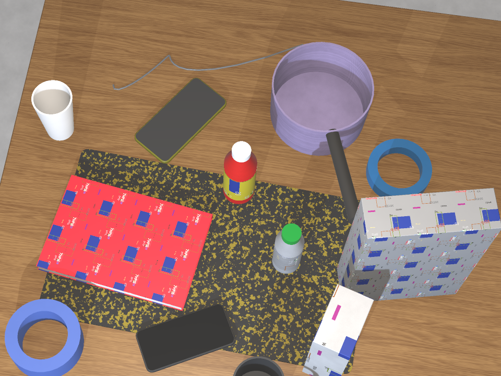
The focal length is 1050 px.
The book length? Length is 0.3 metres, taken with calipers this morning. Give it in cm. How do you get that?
Real span = 30.0 cm (as stated)
Answer: 30.0 cm
